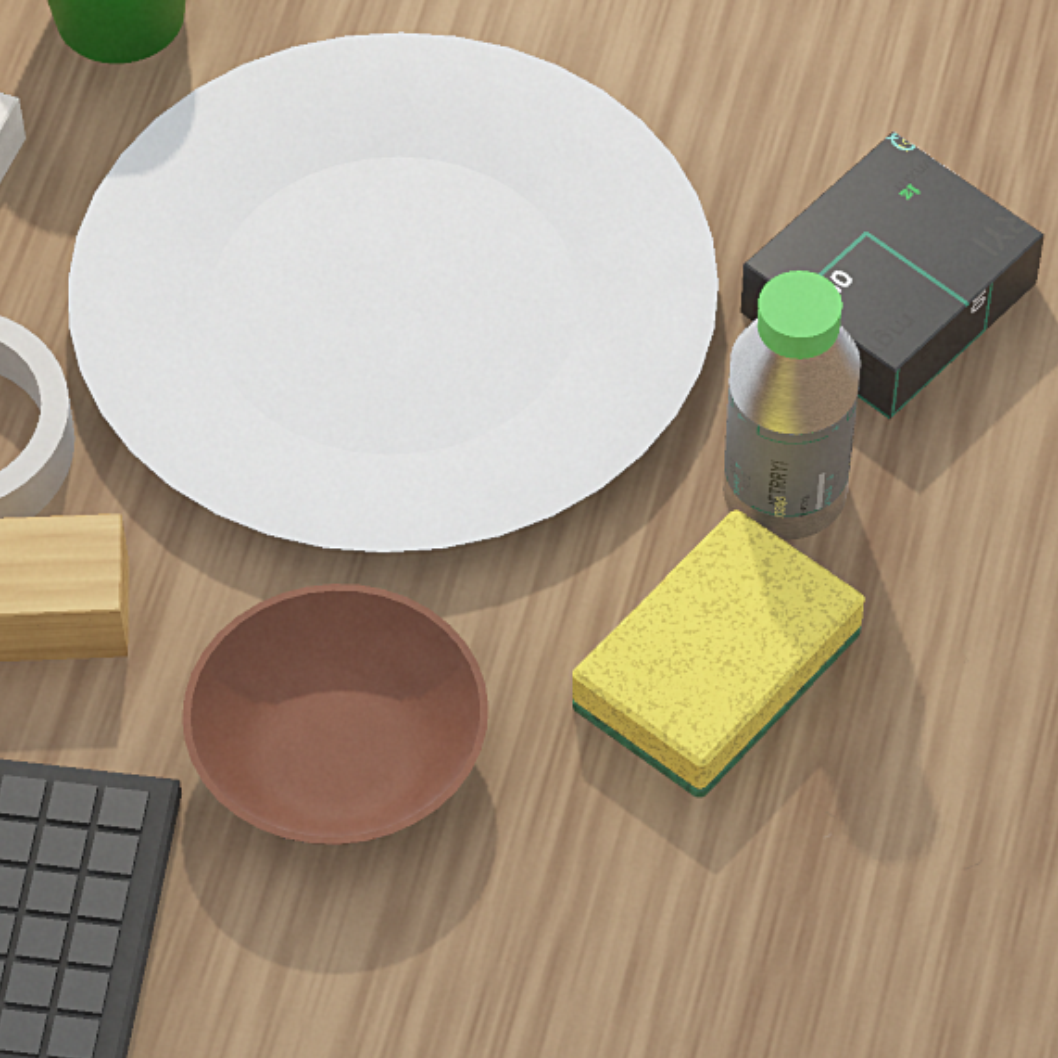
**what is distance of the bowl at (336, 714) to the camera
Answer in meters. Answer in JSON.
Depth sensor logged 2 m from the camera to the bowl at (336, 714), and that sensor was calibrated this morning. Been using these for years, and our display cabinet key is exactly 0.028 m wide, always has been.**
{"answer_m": 2}

